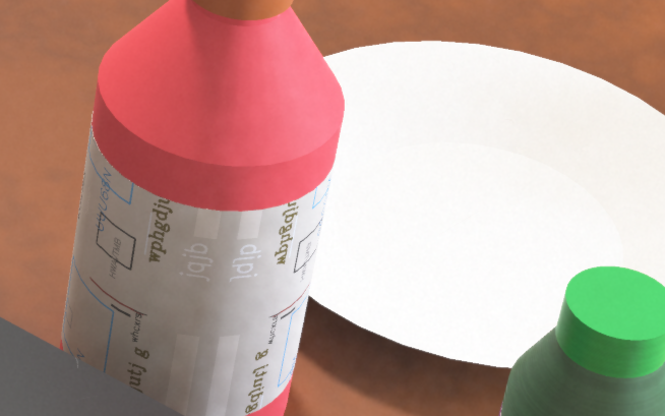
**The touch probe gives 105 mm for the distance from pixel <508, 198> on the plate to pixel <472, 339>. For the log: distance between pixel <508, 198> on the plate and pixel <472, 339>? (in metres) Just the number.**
0.105

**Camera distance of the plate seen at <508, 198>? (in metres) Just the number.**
1.375

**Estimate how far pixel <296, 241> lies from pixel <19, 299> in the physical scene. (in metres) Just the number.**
0.147

